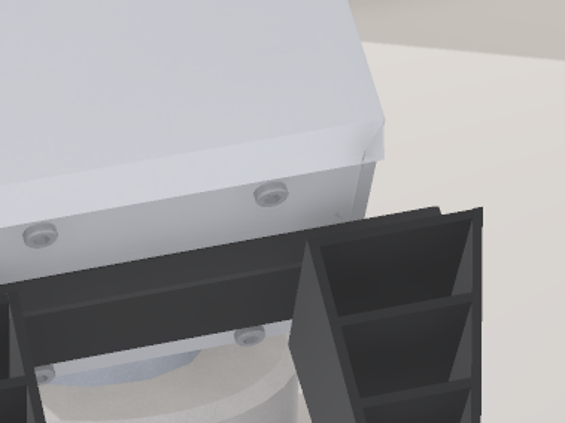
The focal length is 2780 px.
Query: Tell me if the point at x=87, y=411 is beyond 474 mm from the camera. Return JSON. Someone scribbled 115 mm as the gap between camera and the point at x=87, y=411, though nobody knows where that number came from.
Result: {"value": true}
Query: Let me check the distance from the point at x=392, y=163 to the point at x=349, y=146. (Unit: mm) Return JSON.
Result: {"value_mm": 647}
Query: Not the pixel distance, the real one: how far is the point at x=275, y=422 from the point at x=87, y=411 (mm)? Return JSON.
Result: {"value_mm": 58}
